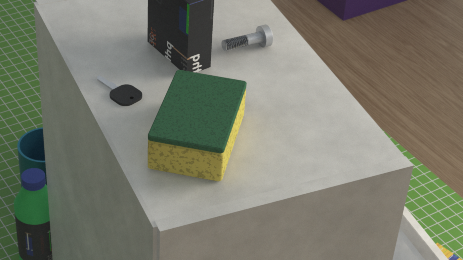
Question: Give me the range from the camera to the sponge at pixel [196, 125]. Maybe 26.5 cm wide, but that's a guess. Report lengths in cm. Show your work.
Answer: True size ~ 7.8 cm
Endpoints: (155, 117), (237, 132)
Size in pixels = sqrt((237 - 155)**2 + (132 - 117)**2) = 83 px
Focal length ~ 1020 px
Distance = focal length * true size / size in pixels = 1020 * 7.8 / 83 = 95.9 cm
